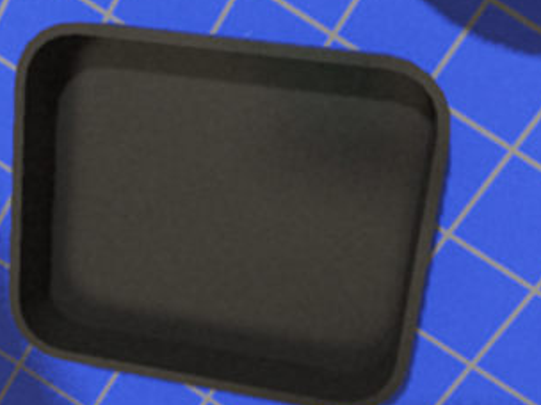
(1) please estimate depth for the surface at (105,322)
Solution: 317 millimetres
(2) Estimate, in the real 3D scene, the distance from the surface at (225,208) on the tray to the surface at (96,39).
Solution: 87 millimetres
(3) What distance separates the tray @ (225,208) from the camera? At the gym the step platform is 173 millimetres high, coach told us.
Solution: 297 millimetres
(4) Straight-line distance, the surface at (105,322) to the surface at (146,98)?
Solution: 103 millimetres
